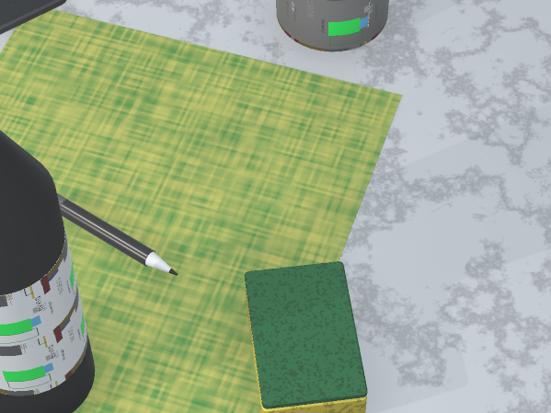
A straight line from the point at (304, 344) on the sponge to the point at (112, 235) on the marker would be 165 mm long.
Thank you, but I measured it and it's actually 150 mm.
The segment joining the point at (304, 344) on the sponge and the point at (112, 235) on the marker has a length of 150 mm.
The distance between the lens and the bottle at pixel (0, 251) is 687 mm.
